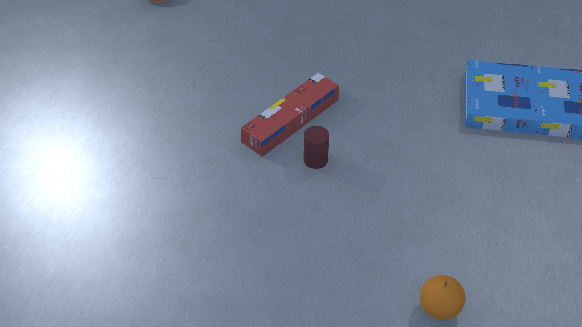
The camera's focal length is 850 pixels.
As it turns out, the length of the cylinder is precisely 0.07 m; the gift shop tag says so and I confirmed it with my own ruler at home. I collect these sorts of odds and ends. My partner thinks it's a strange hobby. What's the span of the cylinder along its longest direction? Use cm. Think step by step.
Real size = 7.0 cm (your figure)
There's nothing to calculate: the length is 7.0 cm.
